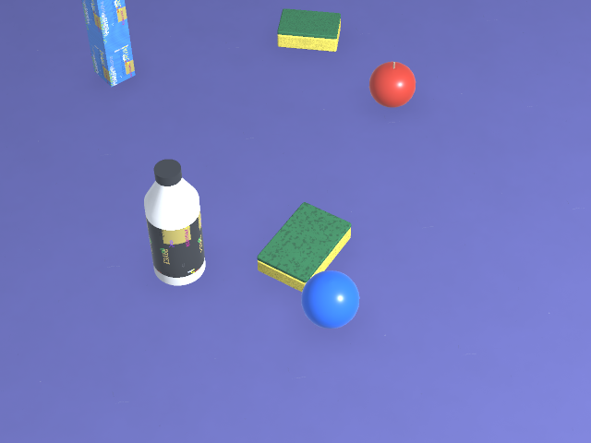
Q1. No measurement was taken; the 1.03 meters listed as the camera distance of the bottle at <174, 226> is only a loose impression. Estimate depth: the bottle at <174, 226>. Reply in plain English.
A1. The camera is separated from the bottle at <174, 226> by 1.23 meters.

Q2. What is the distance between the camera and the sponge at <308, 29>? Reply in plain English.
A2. The depth at the sponge at <308, 29> is 1.59 meters.

